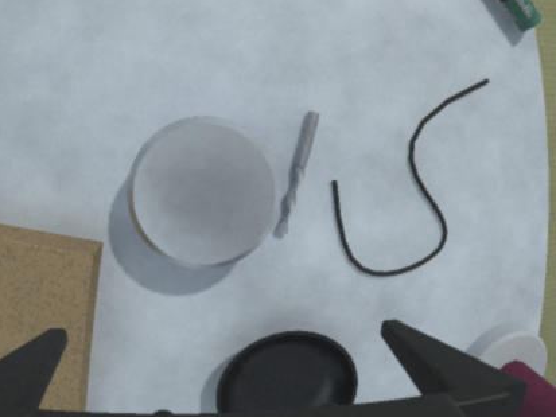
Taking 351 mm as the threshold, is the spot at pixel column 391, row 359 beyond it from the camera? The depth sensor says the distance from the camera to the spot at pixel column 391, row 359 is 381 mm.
Yes.
